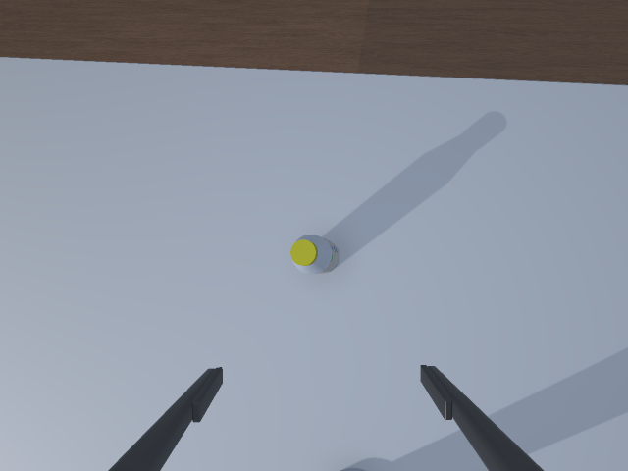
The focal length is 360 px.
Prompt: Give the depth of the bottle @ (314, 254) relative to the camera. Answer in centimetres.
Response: Its depth is about 41 cm.

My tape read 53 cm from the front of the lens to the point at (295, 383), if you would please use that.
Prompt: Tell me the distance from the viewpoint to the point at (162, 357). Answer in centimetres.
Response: The depth is 57.7 cm.

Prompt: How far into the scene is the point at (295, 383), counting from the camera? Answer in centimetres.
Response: No need to estimate: it's 53 cm.

